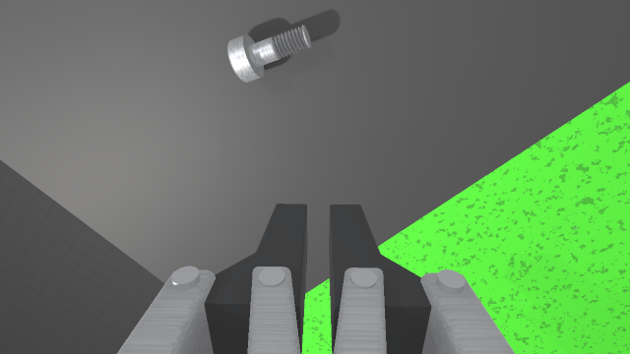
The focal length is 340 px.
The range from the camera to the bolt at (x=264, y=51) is 17.4 cm.
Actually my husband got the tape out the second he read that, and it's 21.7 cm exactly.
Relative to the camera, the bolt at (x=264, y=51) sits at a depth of 21.7 cm.
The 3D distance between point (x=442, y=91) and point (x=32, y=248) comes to 190.8 cm.
